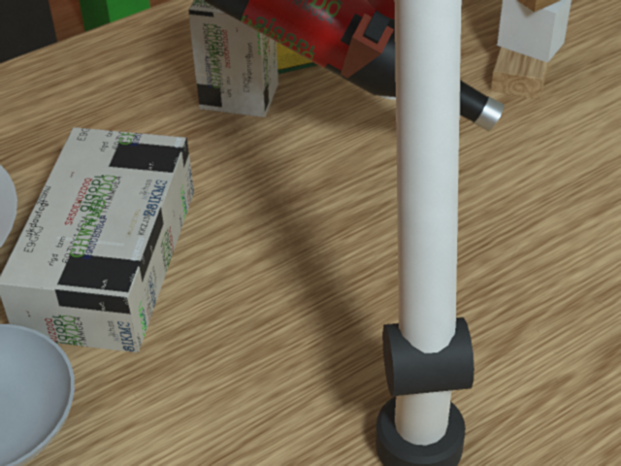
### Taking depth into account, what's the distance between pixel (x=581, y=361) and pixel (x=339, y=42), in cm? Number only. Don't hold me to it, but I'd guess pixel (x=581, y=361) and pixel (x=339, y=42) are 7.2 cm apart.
36.5

